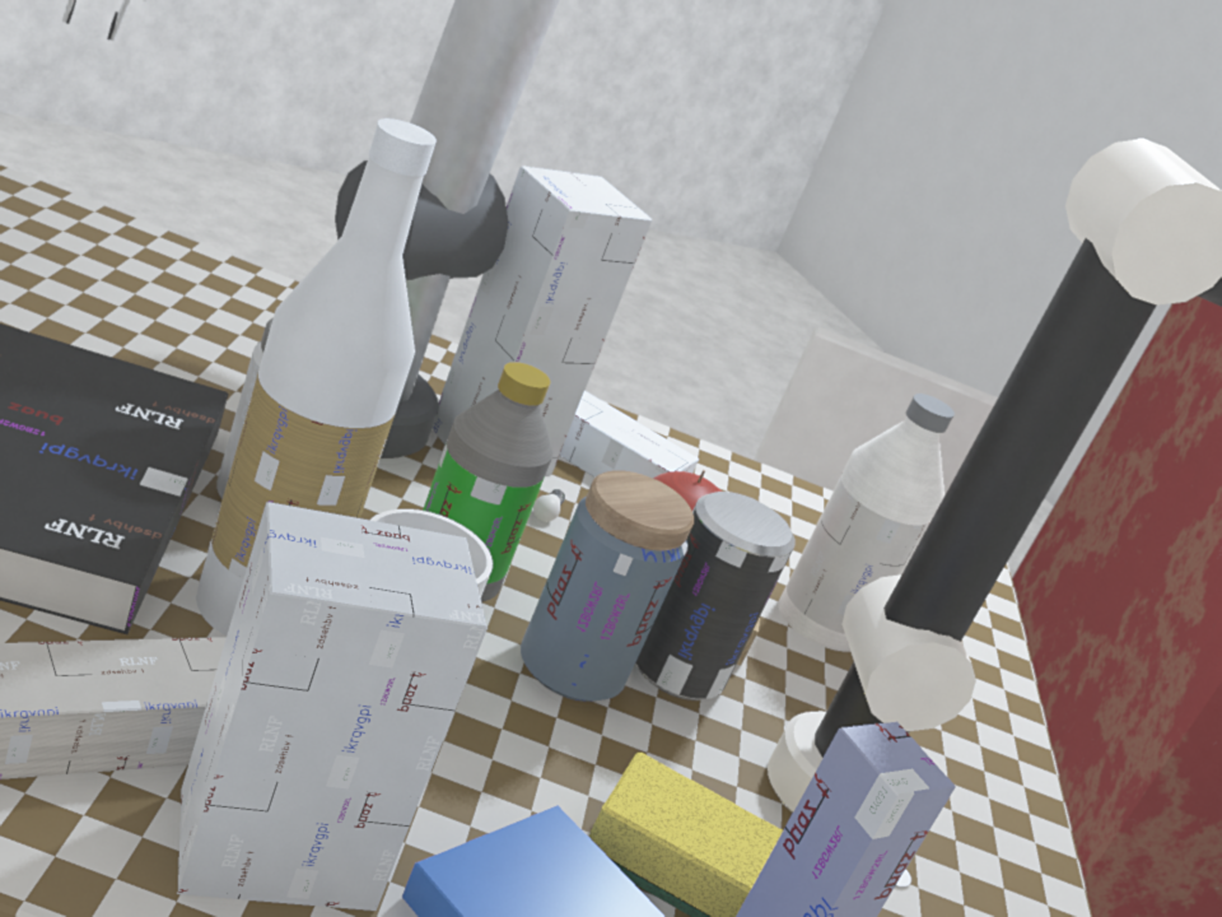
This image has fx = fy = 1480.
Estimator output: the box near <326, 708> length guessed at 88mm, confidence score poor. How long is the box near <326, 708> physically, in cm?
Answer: 18.5 cm.
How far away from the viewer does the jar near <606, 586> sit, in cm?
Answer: 85.6 cm.
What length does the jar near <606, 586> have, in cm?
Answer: 14.1 cm.
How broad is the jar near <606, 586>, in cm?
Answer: 6.8 cm.
